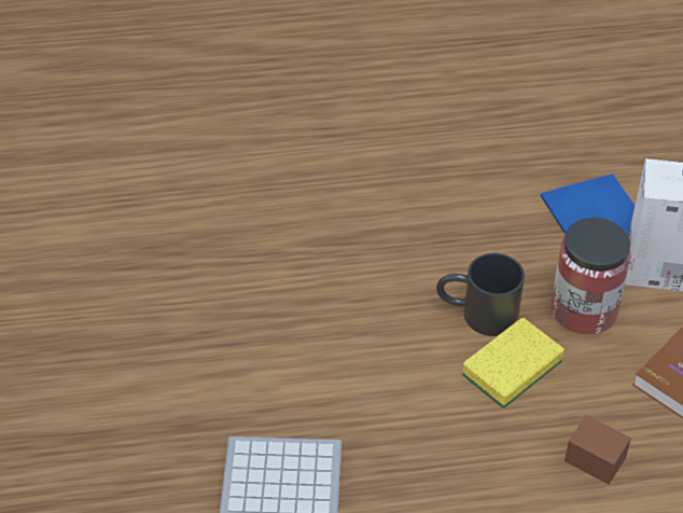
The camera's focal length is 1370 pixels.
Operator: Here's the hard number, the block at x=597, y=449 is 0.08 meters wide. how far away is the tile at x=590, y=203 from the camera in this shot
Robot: 2.41 meters
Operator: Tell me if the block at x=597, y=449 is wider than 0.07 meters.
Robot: yep
